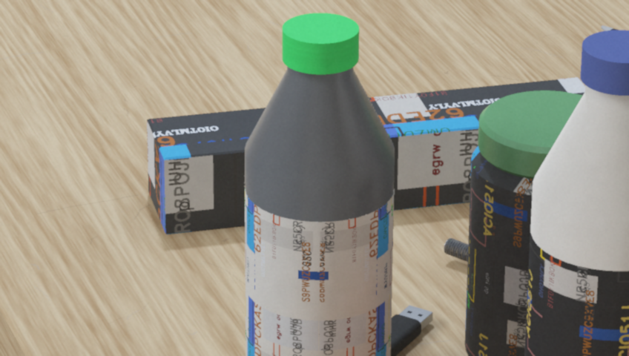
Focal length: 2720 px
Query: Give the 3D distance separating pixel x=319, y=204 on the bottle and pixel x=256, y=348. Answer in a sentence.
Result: Measured point to point, pixel x=319, y=204 on the bottle and pixel x=256, y=348 are 7.9 centimetres apart.
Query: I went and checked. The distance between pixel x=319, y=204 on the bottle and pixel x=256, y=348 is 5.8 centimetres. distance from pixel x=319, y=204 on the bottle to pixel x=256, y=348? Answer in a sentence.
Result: The direct distance between pixel x=319, y=204 on the bottle and pixel x=256, y=348 works out to 5.8 centimetres.
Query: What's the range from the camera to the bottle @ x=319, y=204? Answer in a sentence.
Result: Measured from the camera, the bottle @ x=319, y=204 is 77.9 centimetres away.
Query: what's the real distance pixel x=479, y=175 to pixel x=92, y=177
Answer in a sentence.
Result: The 3D distance between pixel x=479, y=175 and pixel x=92, y=177 comes to 20 centimetres.
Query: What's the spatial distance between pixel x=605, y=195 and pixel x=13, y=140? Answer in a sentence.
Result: The direct distance between pixel x=605, y=195 and pixel x=13, y=140 works out to 32.9 centimetres.
